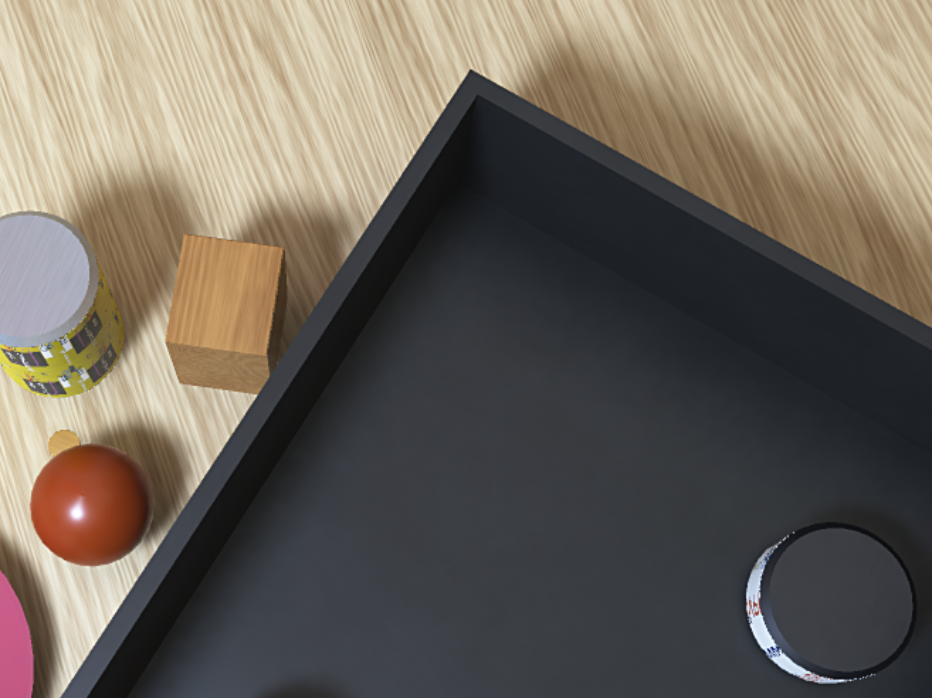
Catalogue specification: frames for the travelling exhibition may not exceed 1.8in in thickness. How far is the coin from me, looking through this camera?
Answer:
33.2in
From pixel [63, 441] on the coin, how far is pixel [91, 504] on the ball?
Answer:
3.3in
